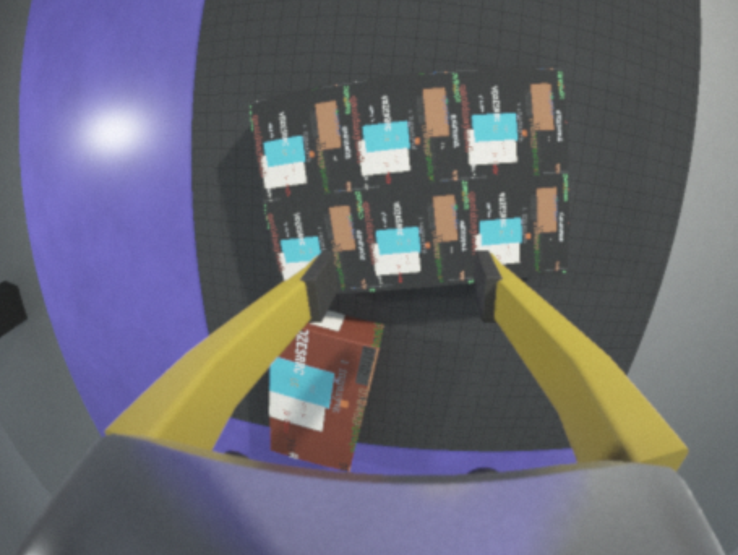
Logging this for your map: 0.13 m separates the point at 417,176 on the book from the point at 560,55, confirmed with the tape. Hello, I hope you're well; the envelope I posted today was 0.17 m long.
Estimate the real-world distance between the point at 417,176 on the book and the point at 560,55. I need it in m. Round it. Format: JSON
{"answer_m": 0.13}

